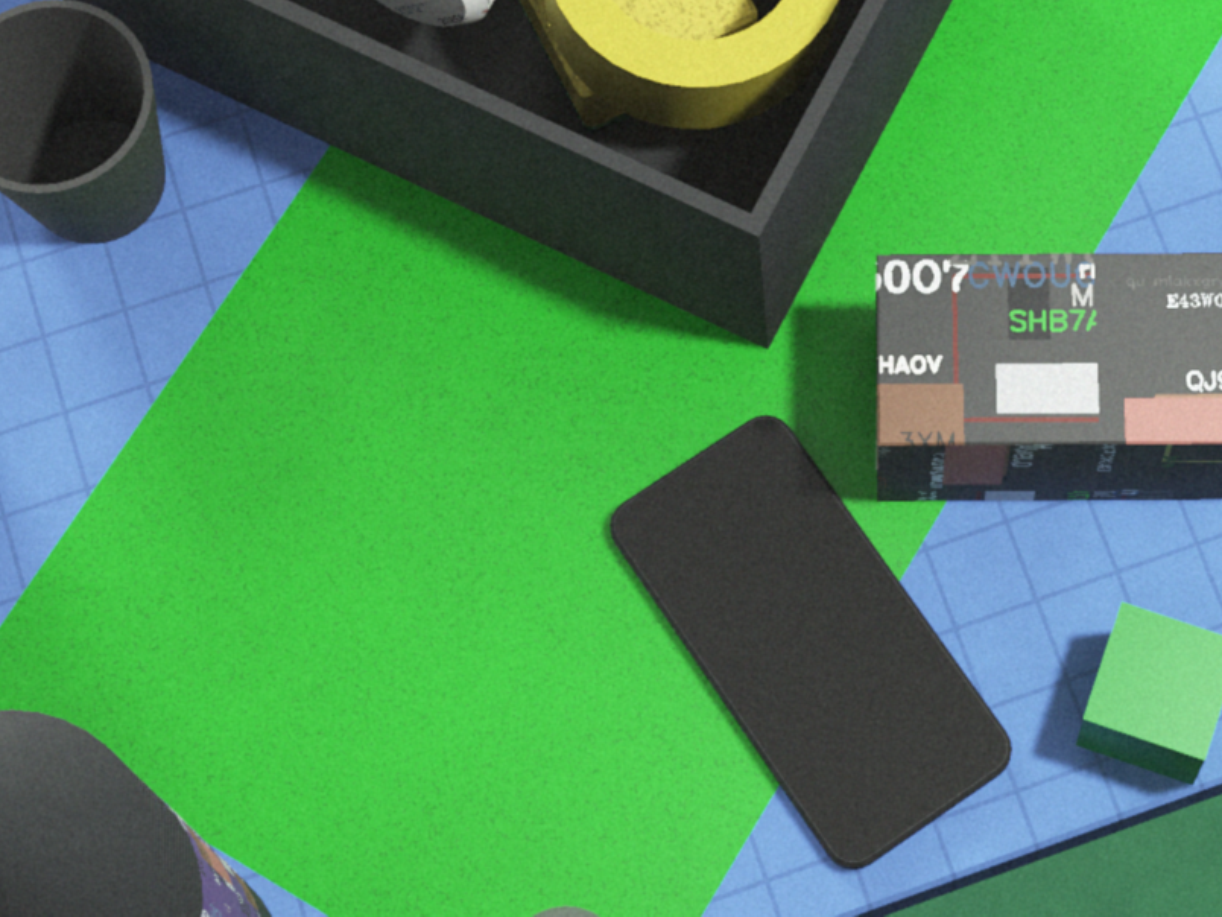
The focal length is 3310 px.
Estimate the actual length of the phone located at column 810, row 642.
My estimate is 159 mm.
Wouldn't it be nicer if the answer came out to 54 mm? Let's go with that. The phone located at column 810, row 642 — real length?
It comes to about 159 mm.
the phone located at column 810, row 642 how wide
77 mm, roughly.
